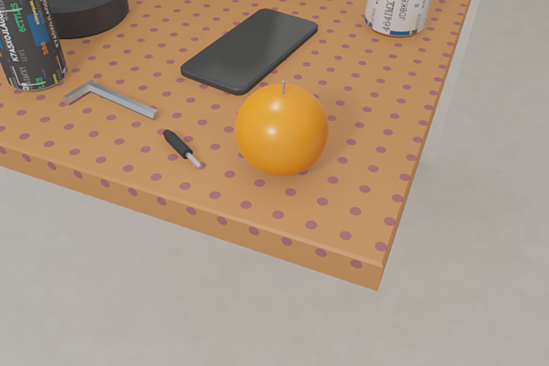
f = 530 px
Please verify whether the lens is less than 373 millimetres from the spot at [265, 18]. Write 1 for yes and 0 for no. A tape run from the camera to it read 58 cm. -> 0
